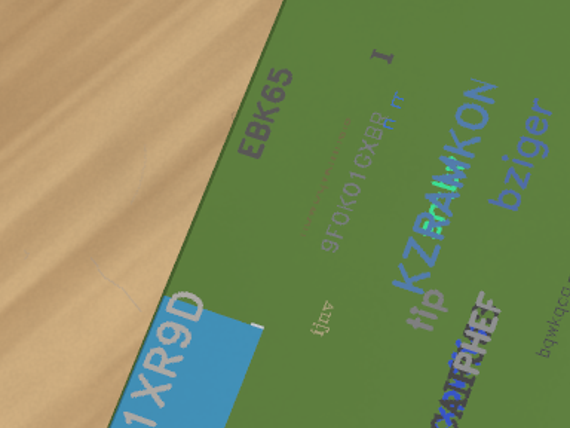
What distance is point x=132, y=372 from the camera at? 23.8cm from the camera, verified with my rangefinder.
23.8cm from the camera.

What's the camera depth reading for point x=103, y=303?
It's 33.3cm away.

